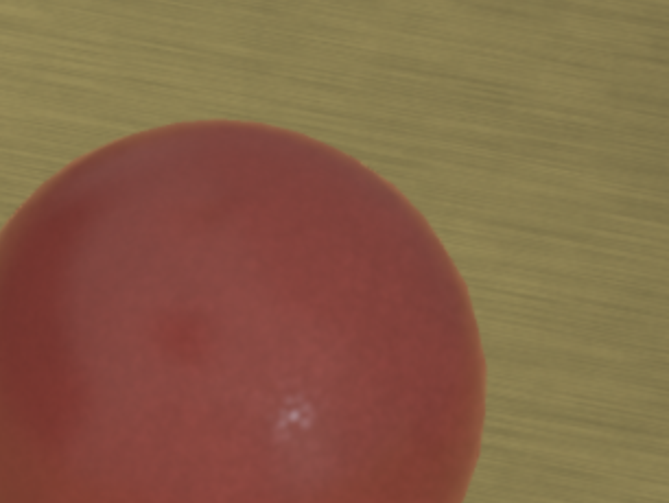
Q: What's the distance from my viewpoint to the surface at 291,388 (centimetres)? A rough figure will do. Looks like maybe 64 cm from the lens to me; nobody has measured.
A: 74 cm.
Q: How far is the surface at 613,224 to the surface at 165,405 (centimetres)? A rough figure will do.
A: 12 cm.
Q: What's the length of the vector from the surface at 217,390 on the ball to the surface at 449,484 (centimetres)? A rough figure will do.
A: 4 cm.
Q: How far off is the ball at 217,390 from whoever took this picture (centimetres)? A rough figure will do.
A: 74 cm.
